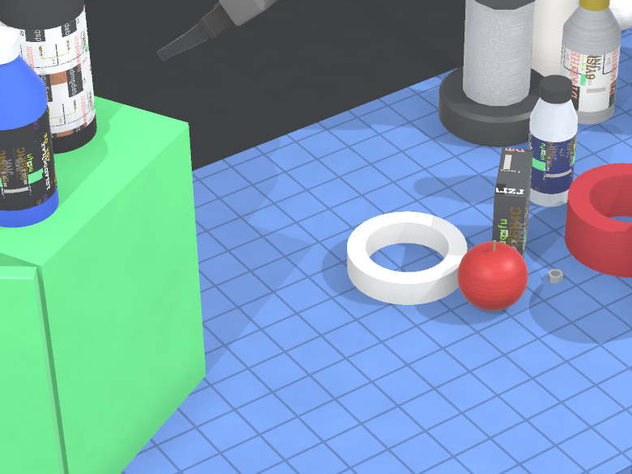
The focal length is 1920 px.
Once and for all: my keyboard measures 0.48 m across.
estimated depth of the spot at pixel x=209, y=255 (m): 1.8
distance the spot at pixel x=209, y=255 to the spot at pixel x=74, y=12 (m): 0.4
